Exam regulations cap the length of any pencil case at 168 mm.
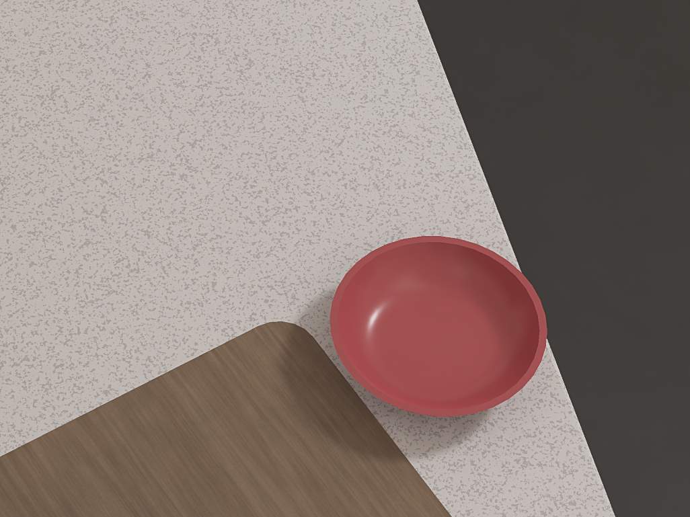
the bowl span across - 84 mm
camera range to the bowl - 956 mm
